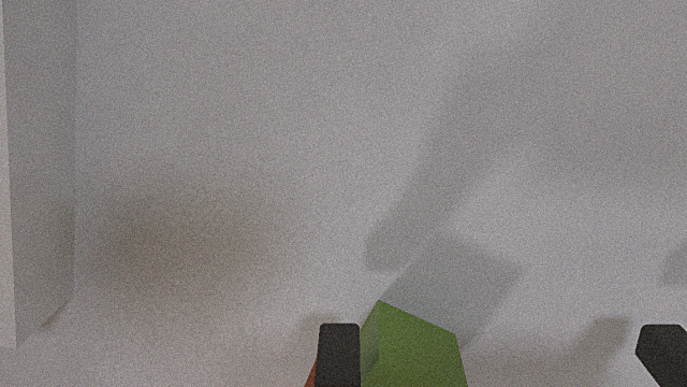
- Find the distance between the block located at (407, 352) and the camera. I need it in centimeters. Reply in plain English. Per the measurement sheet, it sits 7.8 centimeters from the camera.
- The depth of the block located at (407, 352) is 7.8 centimeters.
